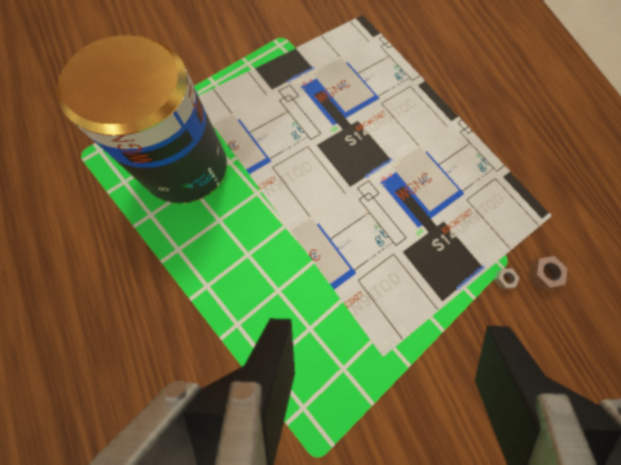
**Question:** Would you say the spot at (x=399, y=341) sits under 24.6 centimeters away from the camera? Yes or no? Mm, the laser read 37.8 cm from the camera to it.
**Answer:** No

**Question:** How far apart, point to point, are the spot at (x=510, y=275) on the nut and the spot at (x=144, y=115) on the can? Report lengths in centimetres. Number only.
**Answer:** 41.7

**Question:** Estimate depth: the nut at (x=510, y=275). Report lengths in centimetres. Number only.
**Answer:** 39.3

